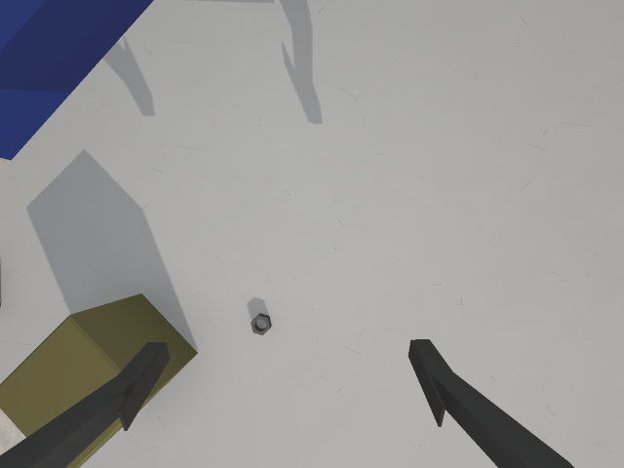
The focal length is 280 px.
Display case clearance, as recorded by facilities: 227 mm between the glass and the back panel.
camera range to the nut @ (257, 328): 201 mm
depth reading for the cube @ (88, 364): 145 mm
